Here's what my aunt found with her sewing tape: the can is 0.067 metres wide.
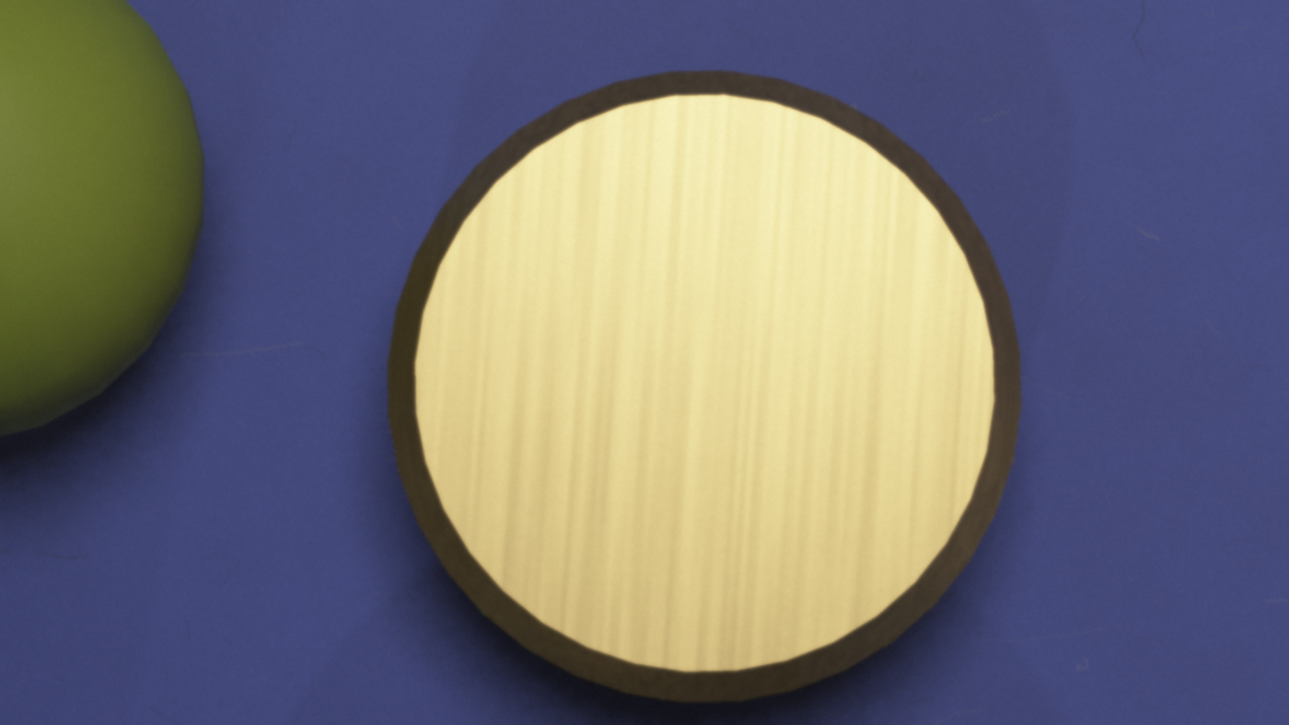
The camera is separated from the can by 0.478 metres.
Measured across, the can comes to 0.067 metres.
